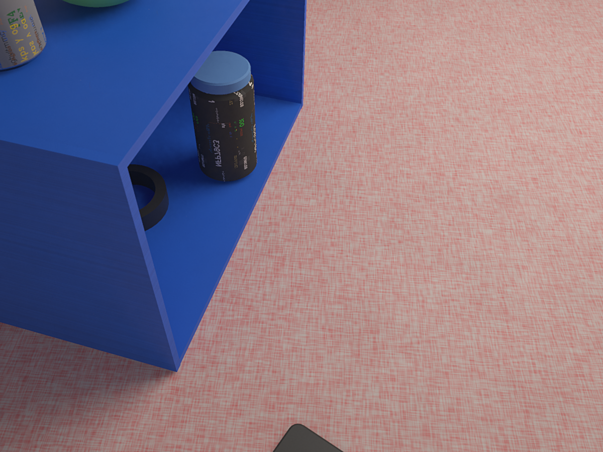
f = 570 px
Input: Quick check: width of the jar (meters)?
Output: Approx. 0.074 m
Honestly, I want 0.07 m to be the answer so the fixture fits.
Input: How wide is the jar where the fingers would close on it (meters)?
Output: Approx. 0.074 m
